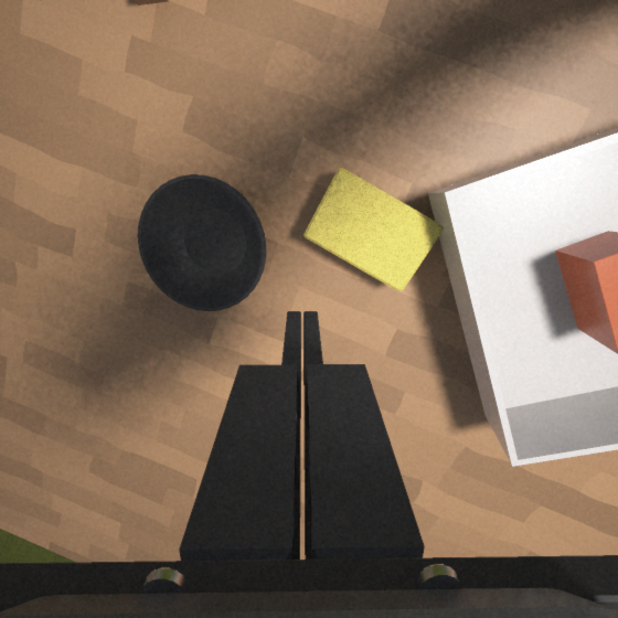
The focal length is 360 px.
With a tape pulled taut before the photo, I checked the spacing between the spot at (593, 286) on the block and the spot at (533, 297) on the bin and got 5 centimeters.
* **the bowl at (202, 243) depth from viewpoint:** 32.2 centimeters.
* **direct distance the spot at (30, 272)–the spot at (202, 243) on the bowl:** 19.1 centimeters.
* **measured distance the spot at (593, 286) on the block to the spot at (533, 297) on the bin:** 5 centimeters.
